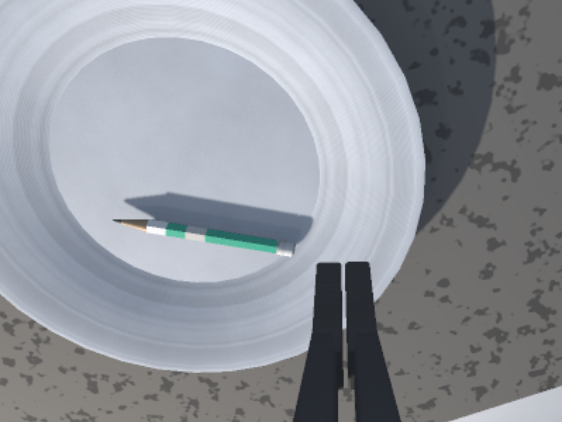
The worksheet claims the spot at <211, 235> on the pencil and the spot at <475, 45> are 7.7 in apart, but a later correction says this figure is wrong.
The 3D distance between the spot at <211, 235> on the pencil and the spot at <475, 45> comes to 5.9 in.
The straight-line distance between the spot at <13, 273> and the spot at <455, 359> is 9.5 in.
